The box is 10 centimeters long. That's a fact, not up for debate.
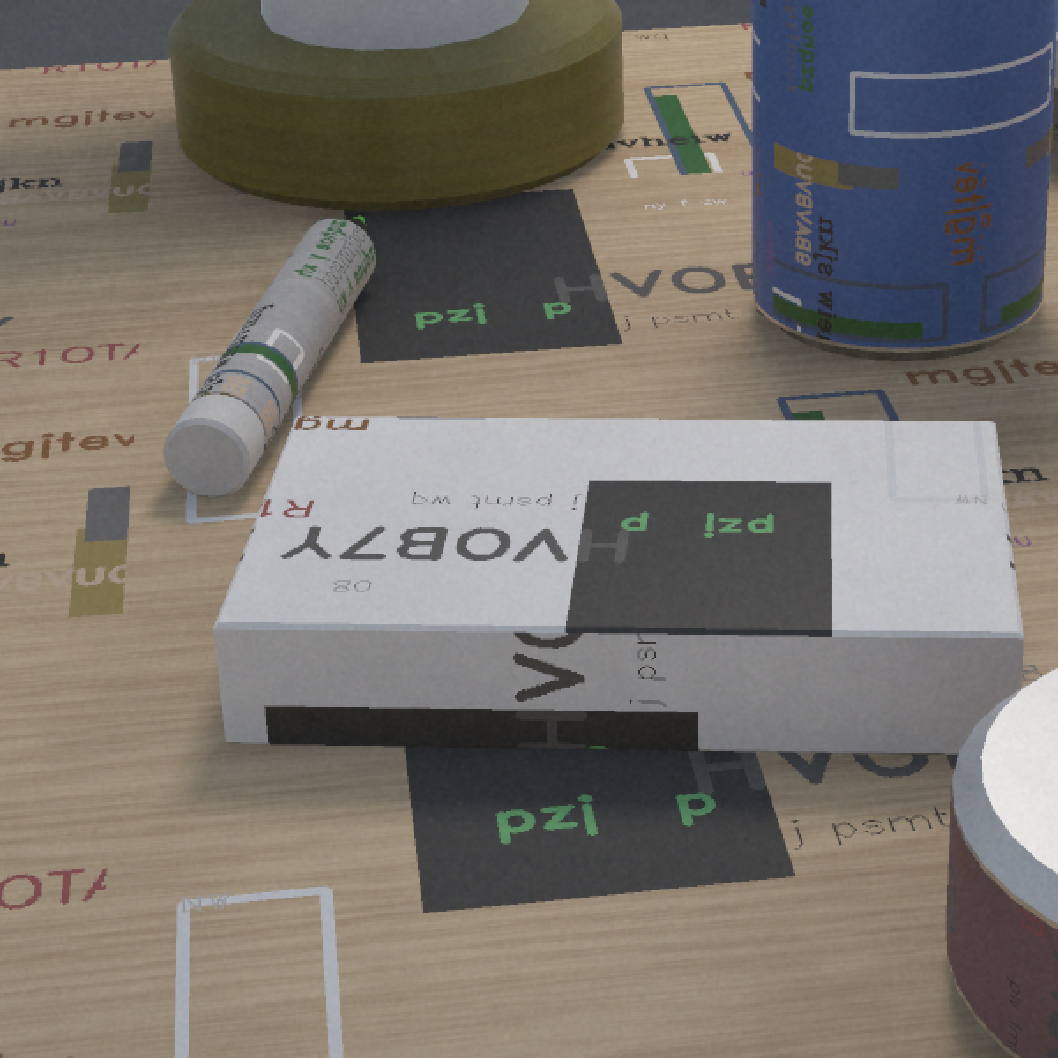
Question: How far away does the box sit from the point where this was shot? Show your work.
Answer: Physical span ≈ 10.0 cm (given)
Edges: (232, 580), (1017, 588)
Span in pixels = sqrt((1017 - 232)^2 + (588 - 580)^2) = 785 px
Focal length ≈ 2680 px
Depth = focal length * physical span / span in pixels = 2680 * 10.0 / 785 = 34.1 cm
